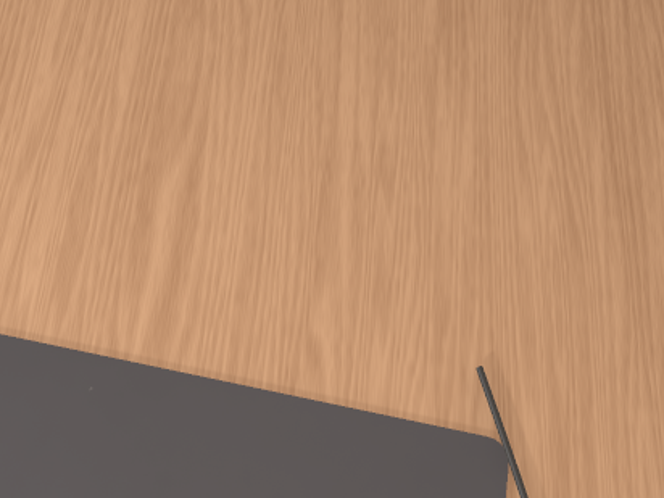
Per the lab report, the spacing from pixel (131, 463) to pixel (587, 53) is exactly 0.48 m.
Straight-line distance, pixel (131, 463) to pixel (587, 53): 0.48 m.
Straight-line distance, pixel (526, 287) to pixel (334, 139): 0.178 m.
